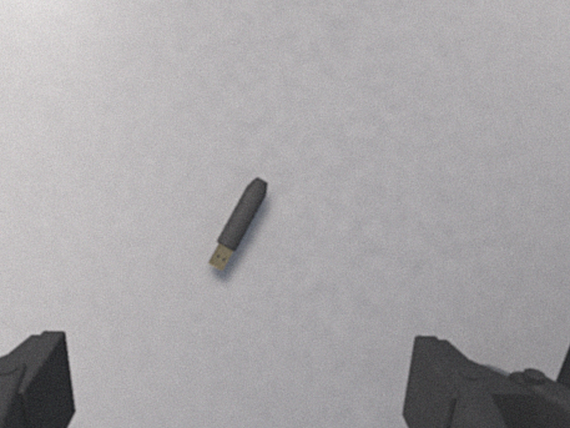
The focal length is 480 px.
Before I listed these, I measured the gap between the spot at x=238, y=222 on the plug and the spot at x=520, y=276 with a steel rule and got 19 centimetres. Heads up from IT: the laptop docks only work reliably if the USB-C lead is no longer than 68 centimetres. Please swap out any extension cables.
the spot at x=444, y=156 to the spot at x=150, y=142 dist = 17 centimetres
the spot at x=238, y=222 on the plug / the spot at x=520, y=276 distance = 19 centimetres
